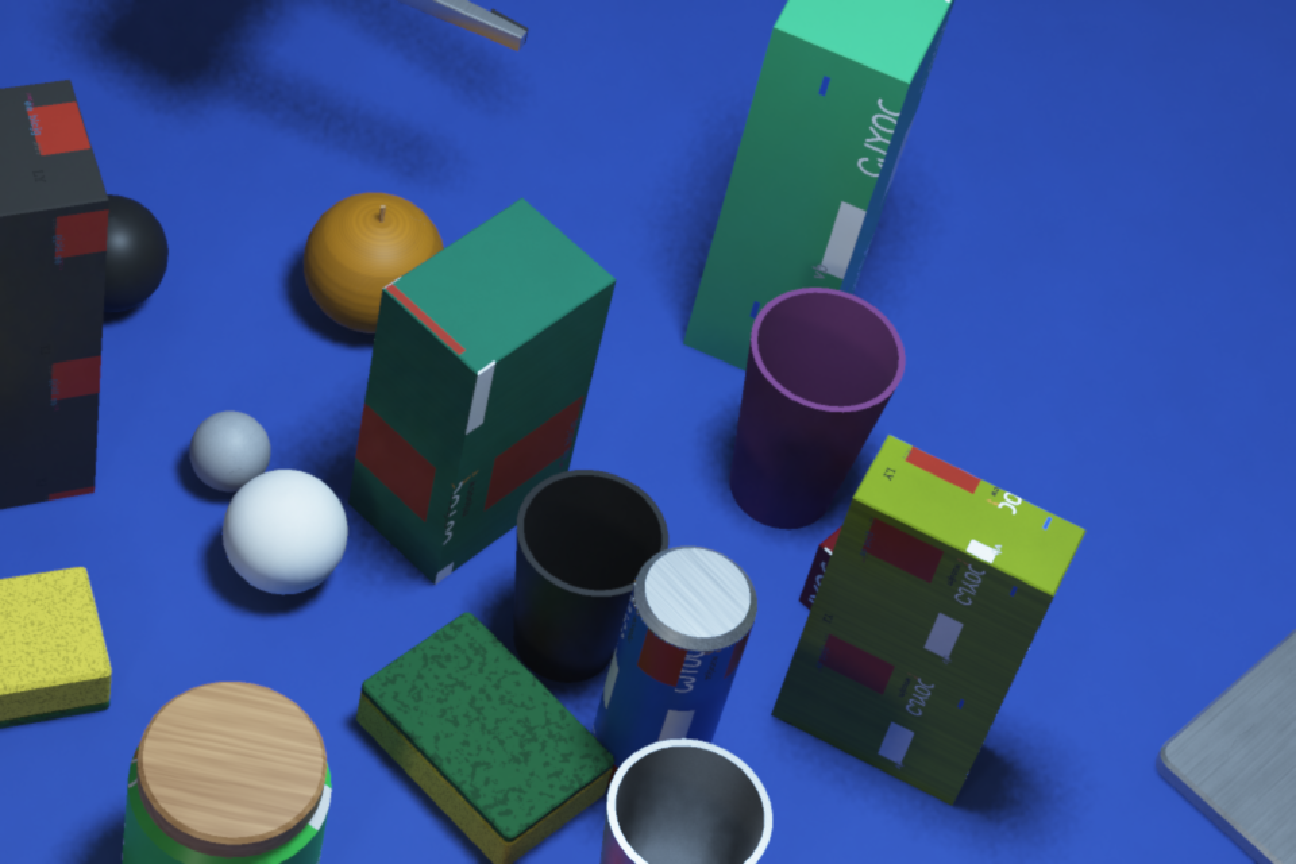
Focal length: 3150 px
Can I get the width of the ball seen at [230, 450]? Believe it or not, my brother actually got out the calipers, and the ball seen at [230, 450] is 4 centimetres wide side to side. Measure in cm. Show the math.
True span ≈ 4.0 cm (given)
There's nothing to calculate: the width is 4.0 cm.
